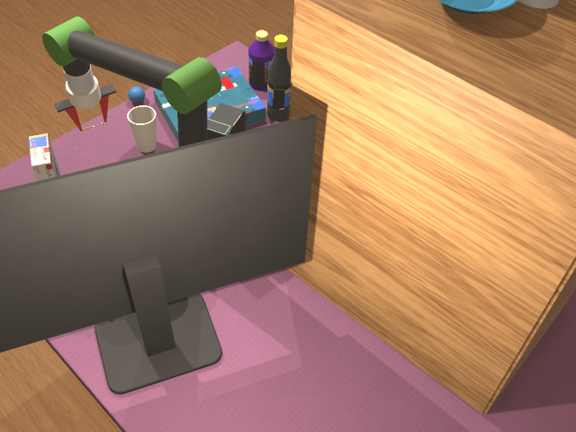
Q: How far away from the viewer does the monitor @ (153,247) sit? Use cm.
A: Depth: 111.6 cm.
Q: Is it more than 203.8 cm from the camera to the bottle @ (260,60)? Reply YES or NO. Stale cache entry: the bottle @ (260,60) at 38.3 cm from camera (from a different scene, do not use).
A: NO.
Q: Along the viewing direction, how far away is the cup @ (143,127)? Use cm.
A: Estimated at 159.4 cm.
